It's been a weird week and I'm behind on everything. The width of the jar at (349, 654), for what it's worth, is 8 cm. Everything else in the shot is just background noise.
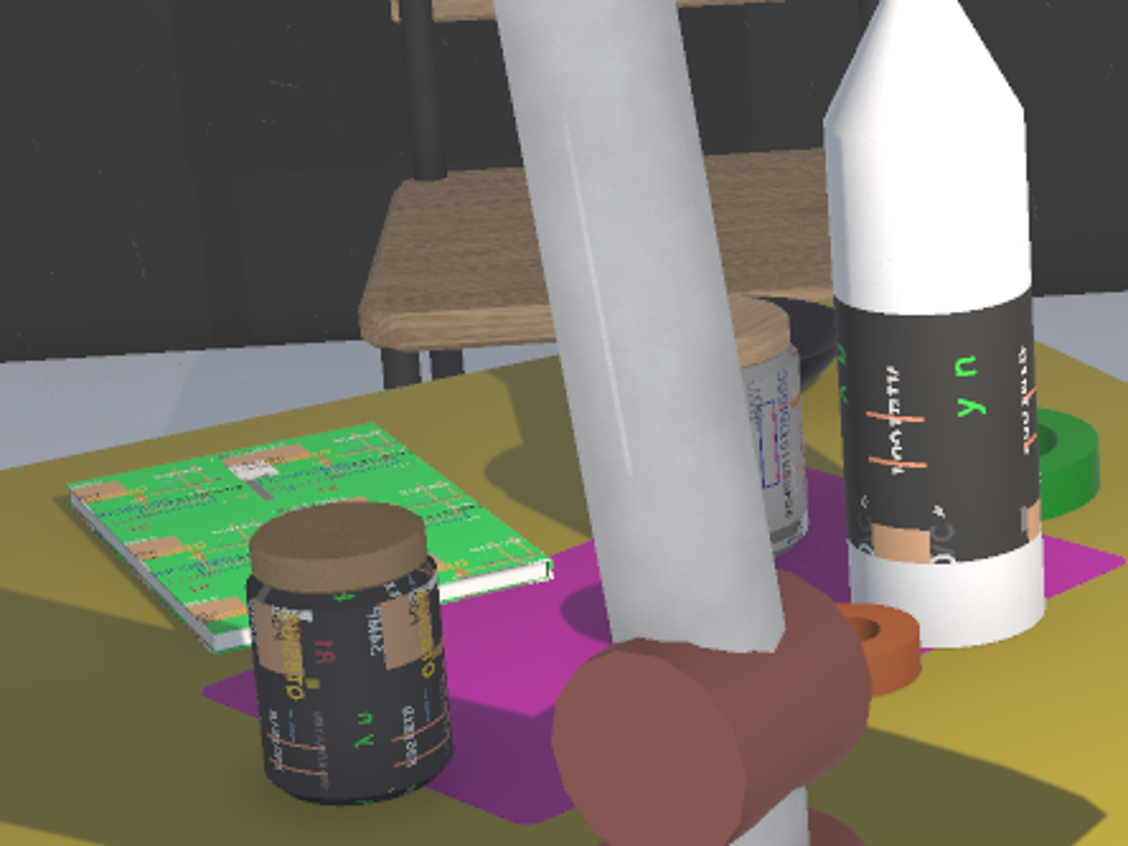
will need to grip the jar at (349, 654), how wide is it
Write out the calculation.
Actual size ~ 8.0 cm (your figure)
Answer: 8.0 cm
